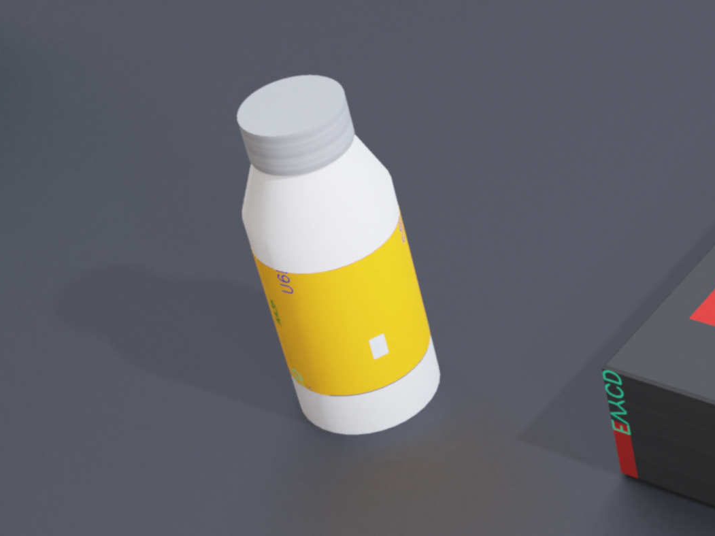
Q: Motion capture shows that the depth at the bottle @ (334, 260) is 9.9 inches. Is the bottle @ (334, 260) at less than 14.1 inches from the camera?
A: yes
